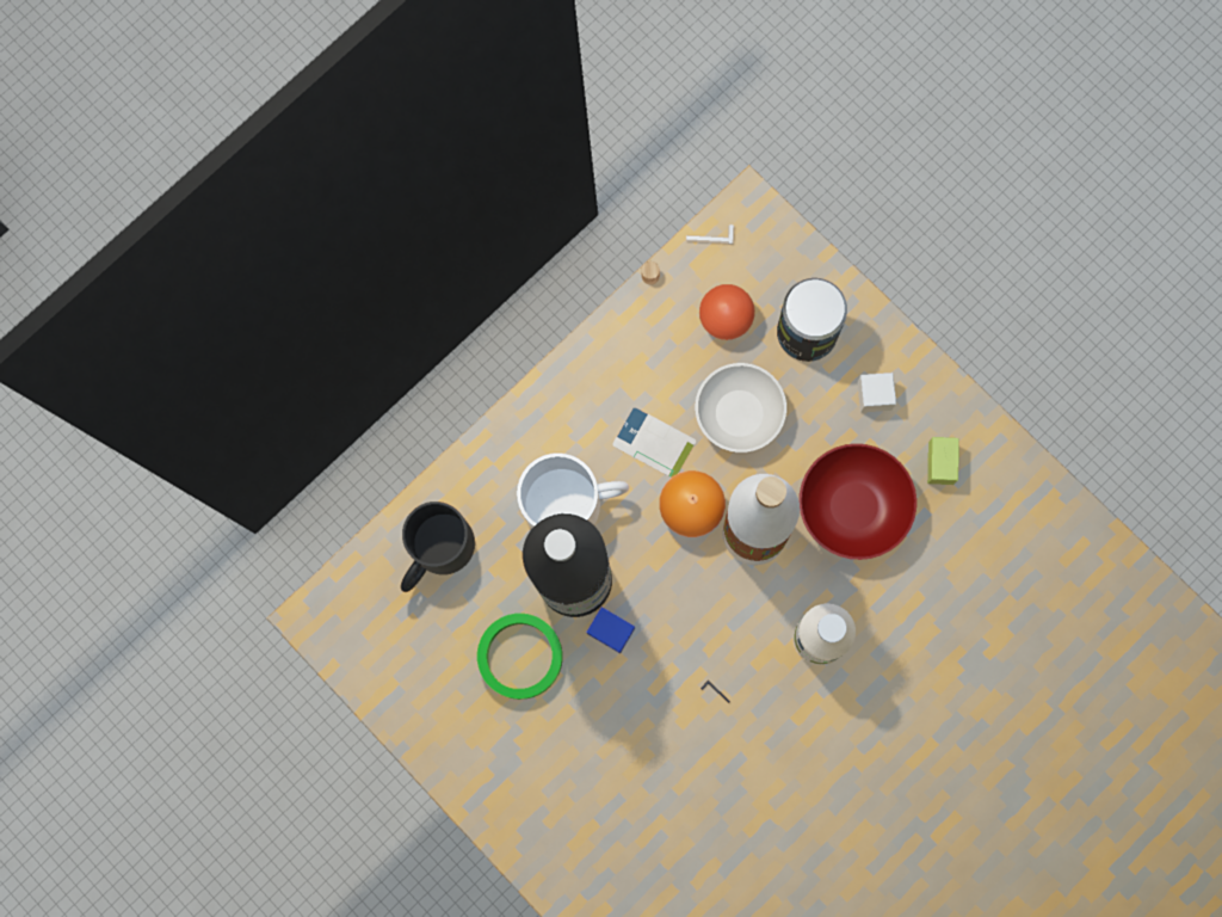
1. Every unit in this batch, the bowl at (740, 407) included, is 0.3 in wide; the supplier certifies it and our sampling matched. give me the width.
0.3 in can't be right. It looks like about 0.3ft.
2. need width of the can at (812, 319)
Roughly 0.2ft
